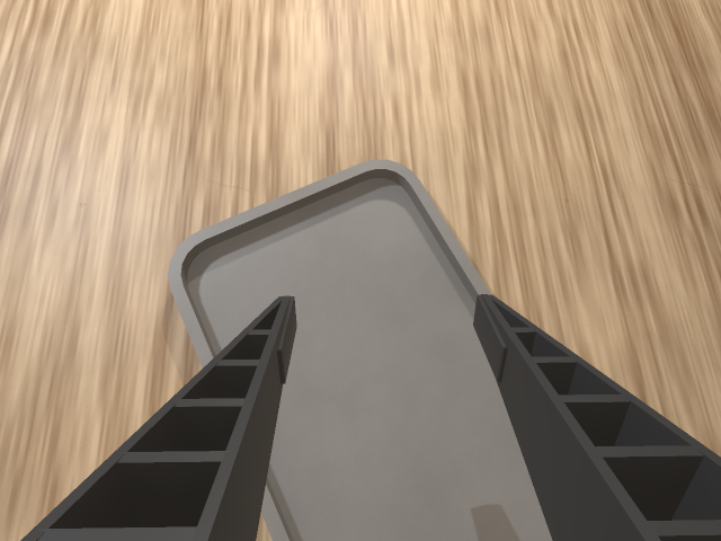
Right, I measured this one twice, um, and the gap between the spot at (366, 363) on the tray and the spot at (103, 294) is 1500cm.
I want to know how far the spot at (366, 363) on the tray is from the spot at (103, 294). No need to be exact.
It looks closer to 16cm, so I'd double-check that 1500cm.
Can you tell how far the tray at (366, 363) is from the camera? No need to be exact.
24cm
